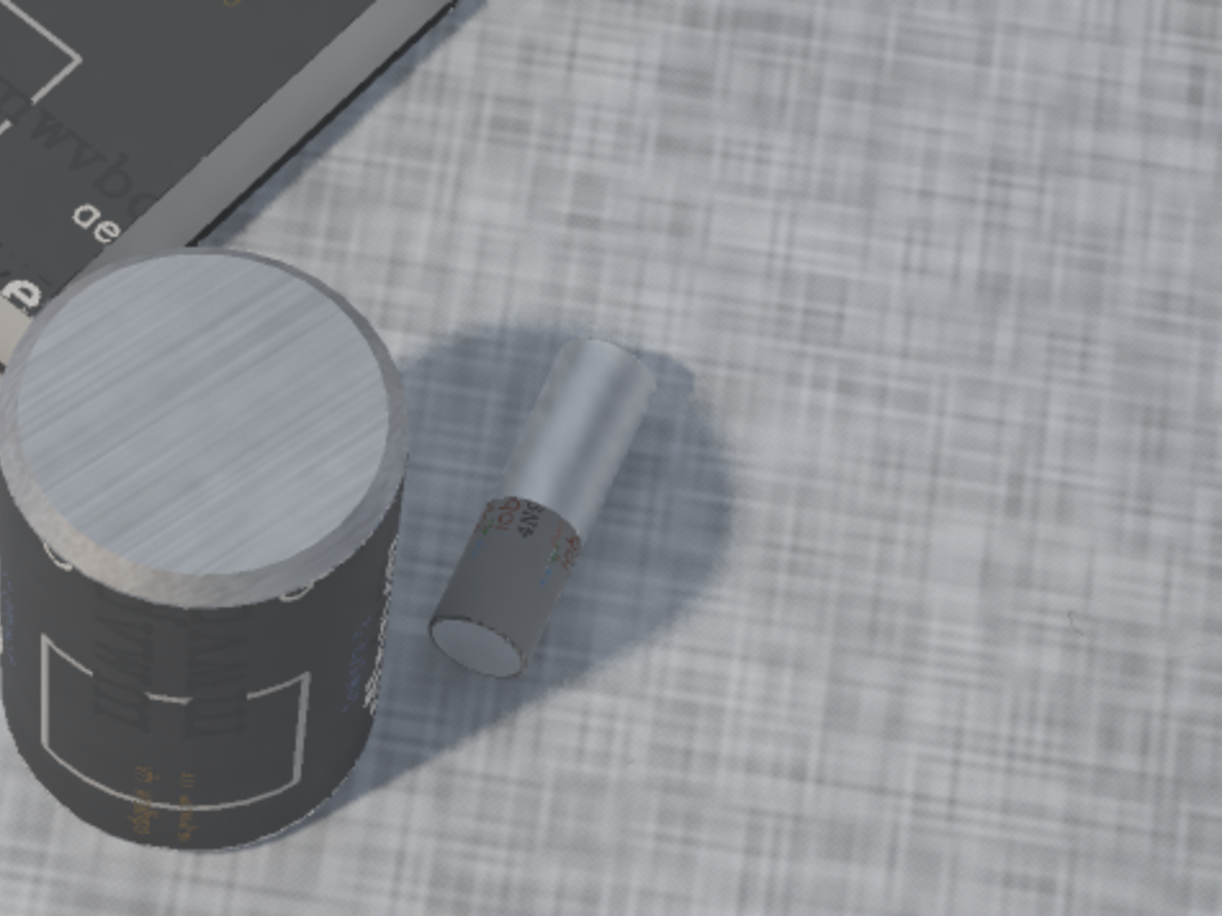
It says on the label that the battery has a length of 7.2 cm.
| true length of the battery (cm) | 7.2 |
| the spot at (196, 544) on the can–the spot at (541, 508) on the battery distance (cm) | 12.6 |
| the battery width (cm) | 2 |
